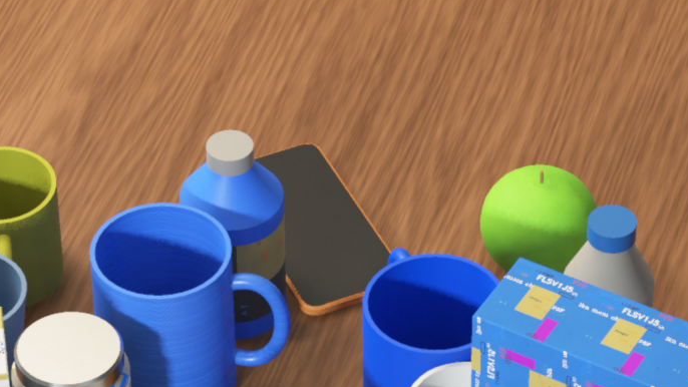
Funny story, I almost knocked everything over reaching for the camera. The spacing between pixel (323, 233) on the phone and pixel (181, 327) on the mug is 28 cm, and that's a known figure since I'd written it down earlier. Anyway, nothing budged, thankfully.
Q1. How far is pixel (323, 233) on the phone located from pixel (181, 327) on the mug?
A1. 28 cm

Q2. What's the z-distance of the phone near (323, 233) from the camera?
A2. 315 cm

